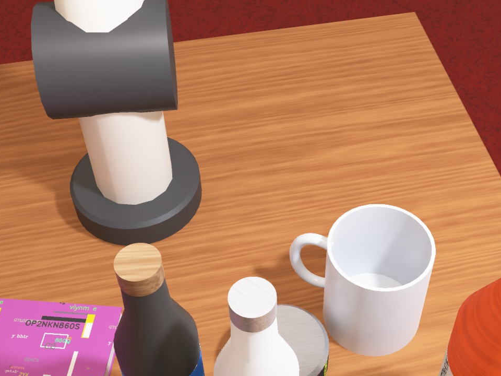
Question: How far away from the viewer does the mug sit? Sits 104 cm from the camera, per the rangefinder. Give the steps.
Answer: Distance from the camera = 104.0 cm, as given
So the depth is 104.0 cm.
